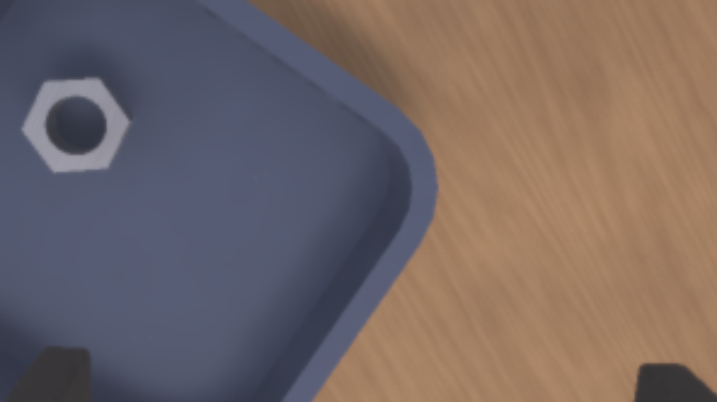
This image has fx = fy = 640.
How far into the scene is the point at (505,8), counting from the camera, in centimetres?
21
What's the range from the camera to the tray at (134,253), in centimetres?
19.6
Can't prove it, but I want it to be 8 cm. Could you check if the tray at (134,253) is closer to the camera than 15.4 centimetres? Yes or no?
No
